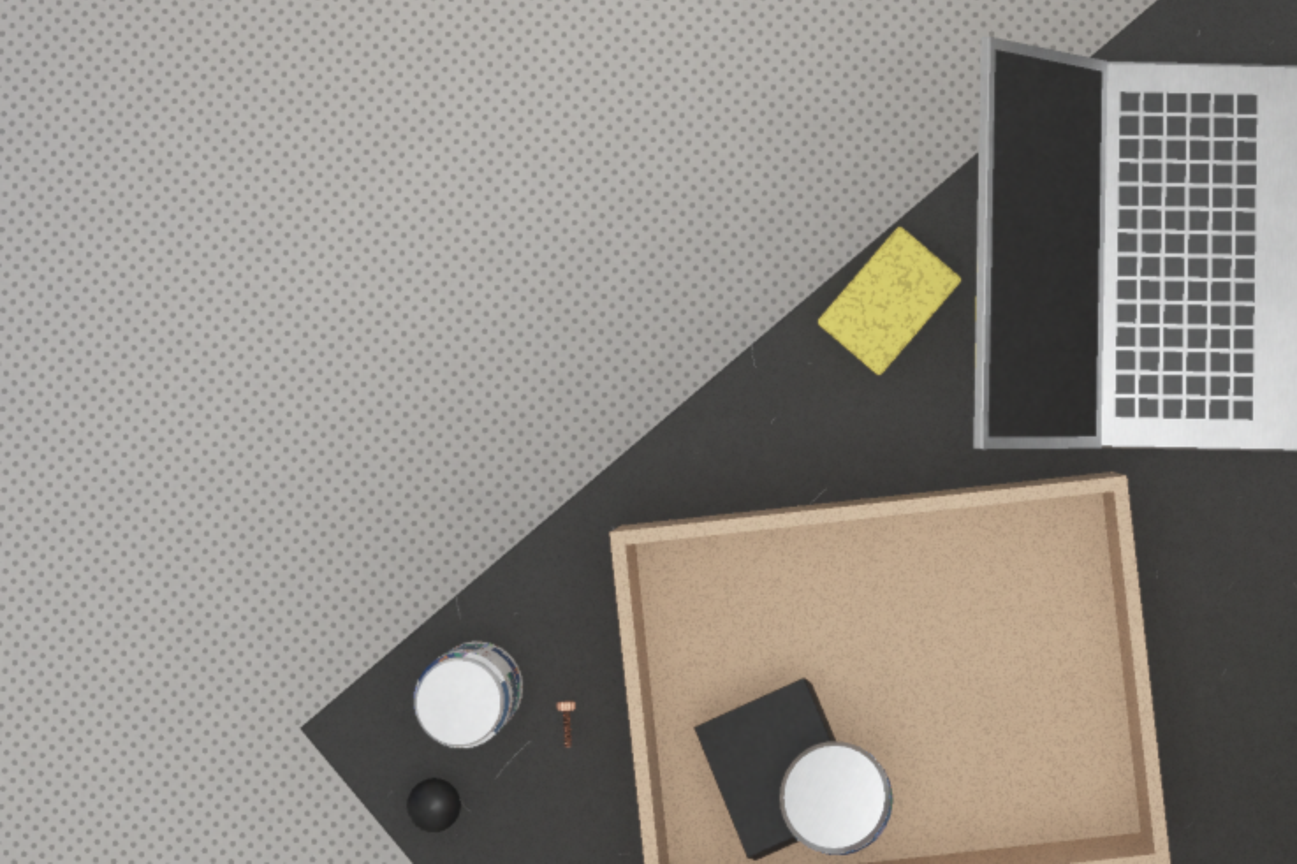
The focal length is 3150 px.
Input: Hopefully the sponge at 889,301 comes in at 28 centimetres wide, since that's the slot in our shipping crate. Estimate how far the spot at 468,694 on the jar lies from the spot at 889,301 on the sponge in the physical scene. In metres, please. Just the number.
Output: 0.45
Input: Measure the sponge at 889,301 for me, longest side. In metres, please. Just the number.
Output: 0.1
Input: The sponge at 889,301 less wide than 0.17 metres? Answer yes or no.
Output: yes
